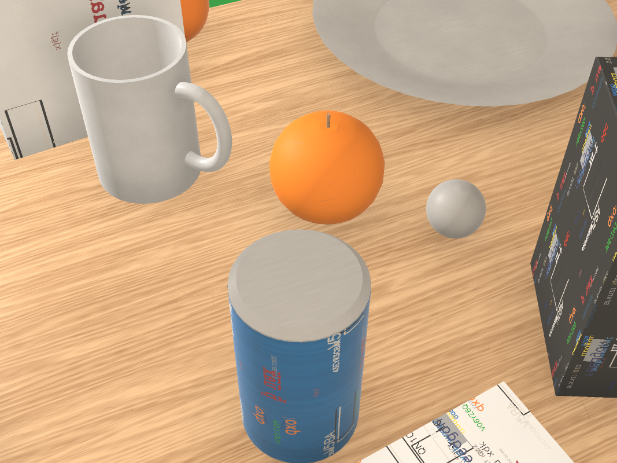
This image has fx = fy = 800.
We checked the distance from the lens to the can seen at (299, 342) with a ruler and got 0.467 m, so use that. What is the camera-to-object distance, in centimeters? The camera is 46.7 centimeters from the can seen at (299, 342).
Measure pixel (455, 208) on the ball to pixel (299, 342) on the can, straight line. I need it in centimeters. 28 centimeters
